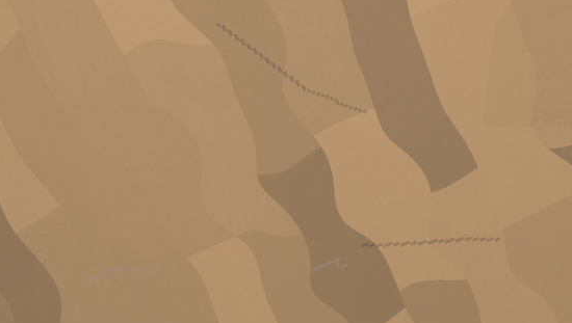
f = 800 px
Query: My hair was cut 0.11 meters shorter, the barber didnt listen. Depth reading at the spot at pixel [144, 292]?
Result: ~0.154 meters
